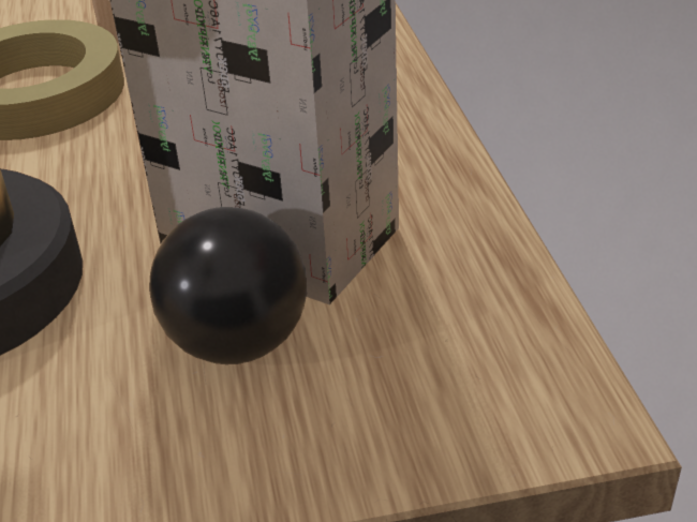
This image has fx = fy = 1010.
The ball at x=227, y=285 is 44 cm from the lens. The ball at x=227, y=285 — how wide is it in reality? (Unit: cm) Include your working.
Distance from the camera ≈ 44.0 cm (given)
Edge pixels: (149, 285), (306, 285)
Size in pixels = 306 - 149 = 157 px
Physical size = distance from the camera × size in pixels / focal length = 44.0 × 157 / 1010 = 6.8 cm
